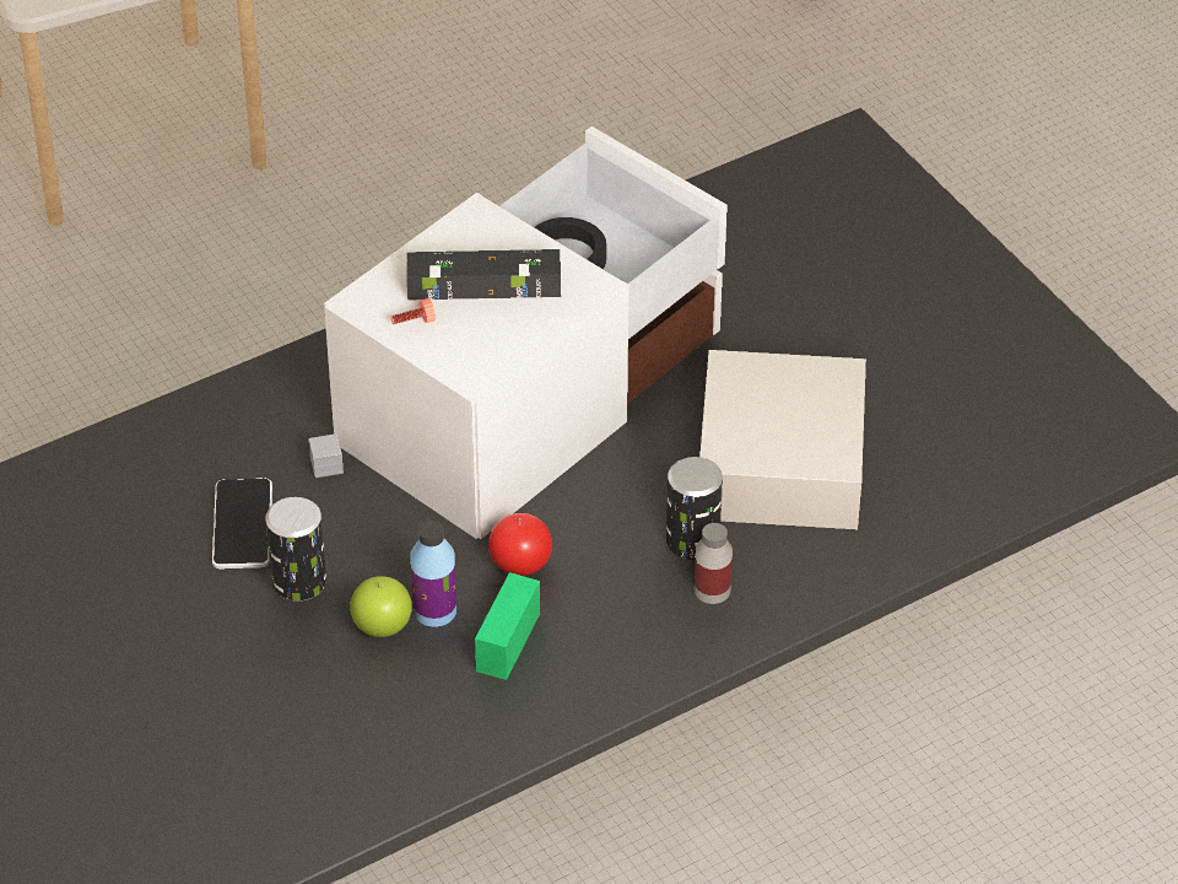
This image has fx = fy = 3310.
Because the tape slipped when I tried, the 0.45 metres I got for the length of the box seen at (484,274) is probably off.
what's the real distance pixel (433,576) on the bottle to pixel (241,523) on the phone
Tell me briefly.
approx 0.31 metres

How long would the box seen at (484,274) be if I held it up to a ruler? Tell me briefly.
close to 0.19 metres

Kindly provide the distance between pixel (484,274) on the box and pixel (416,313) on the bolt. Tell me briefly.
Just about 0.1 metres.

